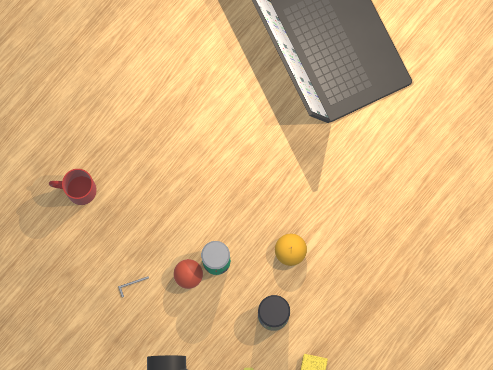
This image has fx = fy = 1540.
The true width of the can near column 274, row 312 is 0.07 metres.
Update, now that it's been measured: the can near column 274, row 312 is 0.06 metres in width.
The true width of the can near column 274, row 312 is 0.06 metres.
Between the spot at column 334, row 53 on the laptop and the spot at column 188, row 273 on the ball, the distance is 0.53 metres.
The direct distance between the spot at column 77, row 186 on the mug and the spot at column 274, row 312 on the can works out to 0.47 metres.
